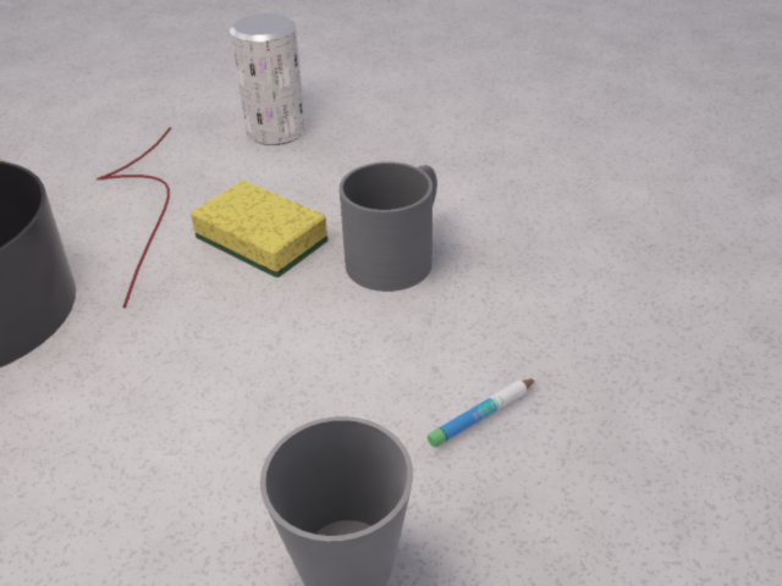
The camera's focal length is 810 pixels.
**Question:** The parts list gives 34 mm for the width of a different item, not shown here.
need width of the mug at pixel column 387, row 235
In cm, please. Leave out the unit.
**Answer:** 7.2

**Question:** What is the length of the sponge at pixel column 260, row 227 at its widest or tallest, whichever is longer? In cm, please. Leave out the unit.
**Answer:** 10.8

